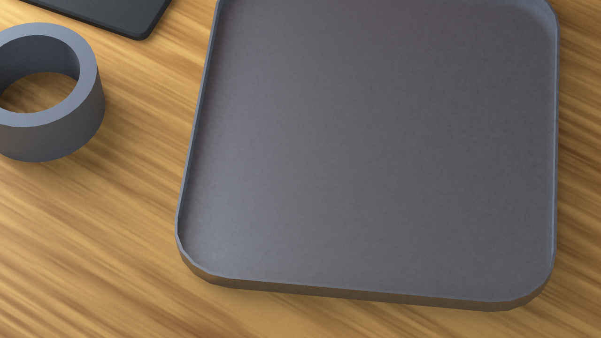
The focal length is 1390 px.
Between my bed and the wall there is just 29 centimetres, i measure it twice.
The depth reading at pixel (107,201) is 106.5 centimetres.
